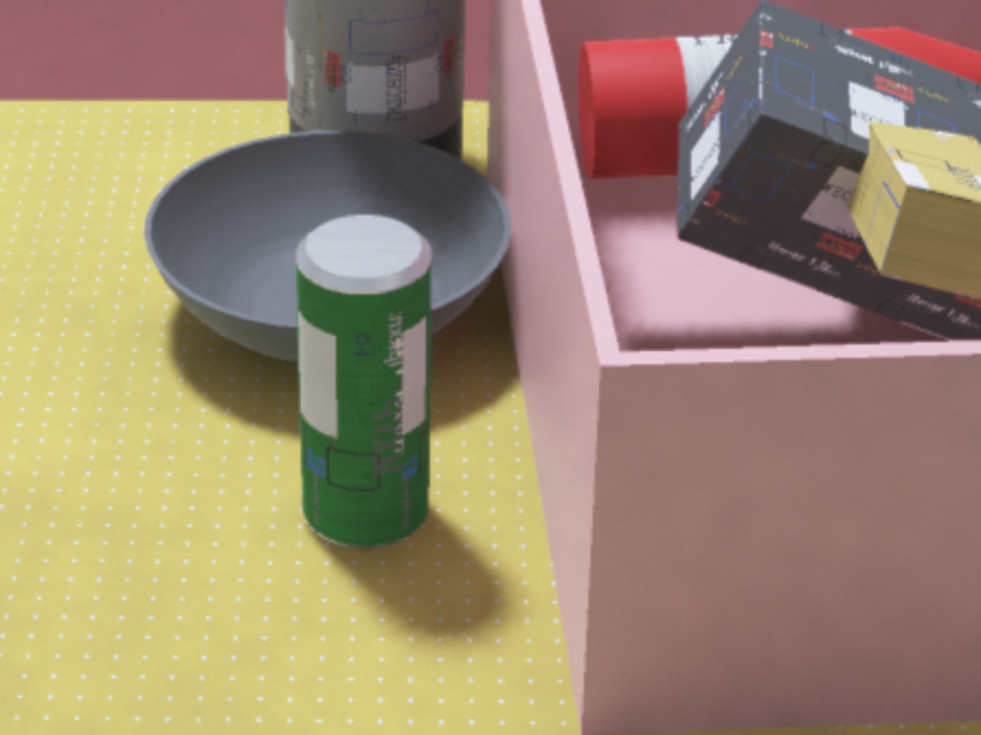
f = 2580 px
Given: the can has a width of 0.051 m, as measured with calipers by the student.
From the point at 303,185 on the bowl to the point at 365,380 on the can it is 0.252 m.
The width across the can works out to 0.051 m.
